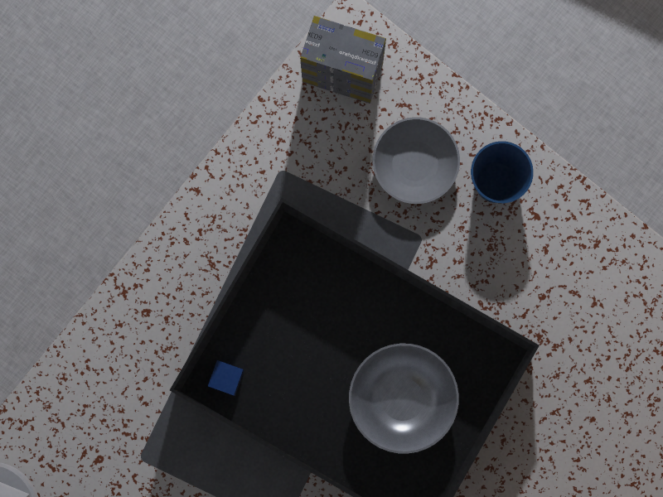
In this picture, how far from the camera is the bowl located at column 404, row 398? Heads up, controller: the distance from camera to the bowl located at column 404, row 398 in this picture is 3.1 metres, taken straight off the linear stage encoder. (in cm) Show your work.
Distance from the camera: about 310.0 cm (from the question)
So the depth is 310.0 cm.
